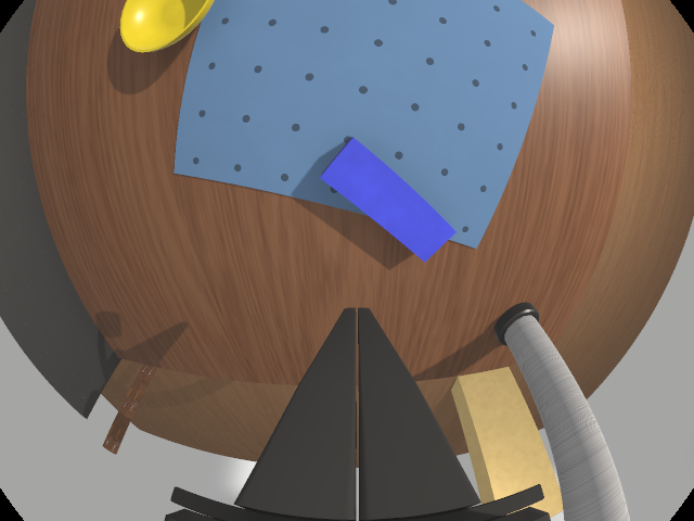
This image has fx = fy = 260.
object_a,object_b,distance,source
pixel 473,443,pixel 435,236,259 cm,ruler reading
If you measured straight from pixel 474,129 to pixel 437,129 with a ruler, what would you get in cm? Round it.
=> It comes to 6 cm.
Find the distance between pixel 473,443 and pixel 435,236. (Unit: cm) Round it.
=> You said it's 259 cm.
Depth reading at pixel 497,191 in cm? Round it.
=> 36 cm from the camera.
